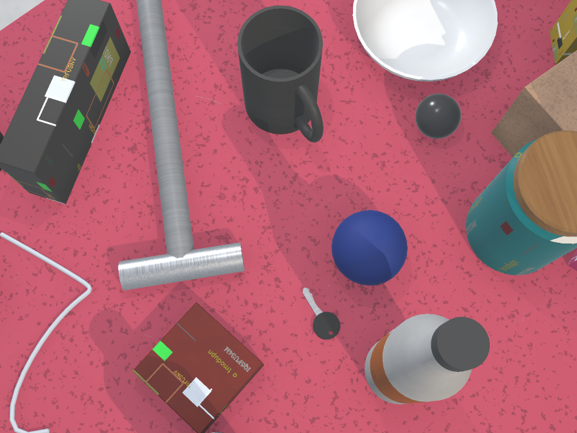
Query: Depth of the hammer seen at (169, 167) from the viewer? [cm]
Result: 63.7
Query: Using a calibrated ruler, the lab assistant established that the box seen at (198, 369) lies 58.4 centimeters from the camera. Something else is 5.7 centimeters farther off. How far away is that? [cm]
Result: 64.1
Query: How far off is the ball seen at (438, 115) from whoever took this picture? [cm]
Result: 63.7
